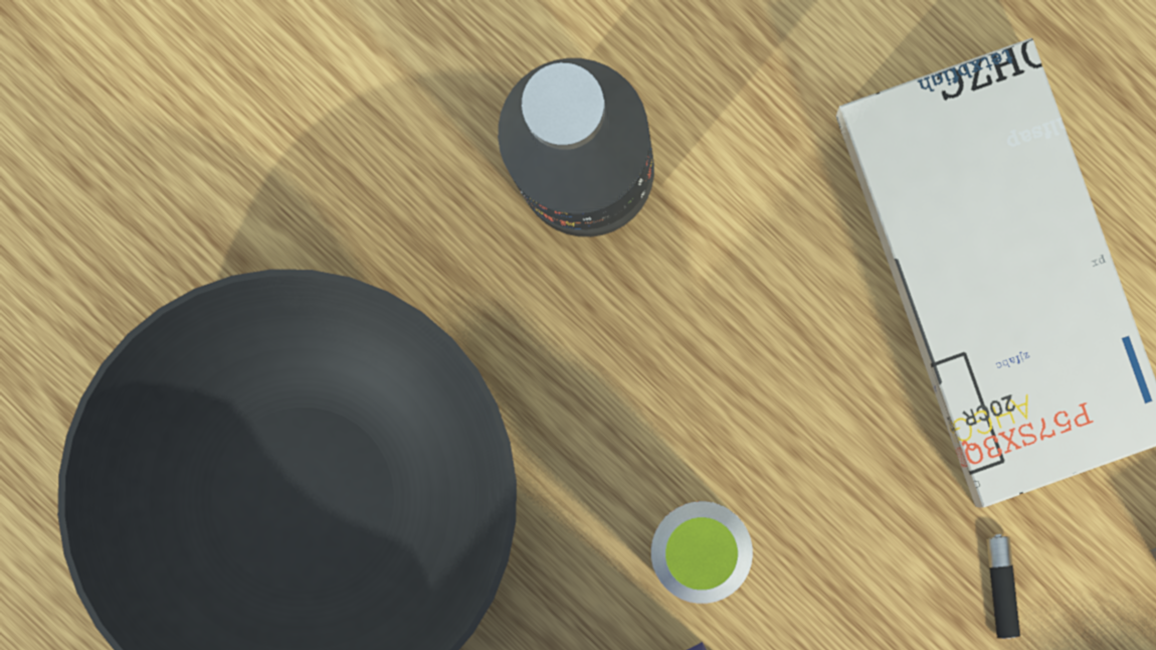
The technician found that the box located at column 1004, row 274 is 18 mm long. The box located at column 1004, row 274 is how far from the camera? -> 134.2 centimeters
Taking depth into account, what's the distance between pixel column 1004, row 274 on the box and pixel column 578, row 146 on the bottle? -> 25.2 centimeters
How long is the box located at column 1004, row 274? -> Roughly 18.2 centimeters. The 18 mm figure must have the wrong number or unit.
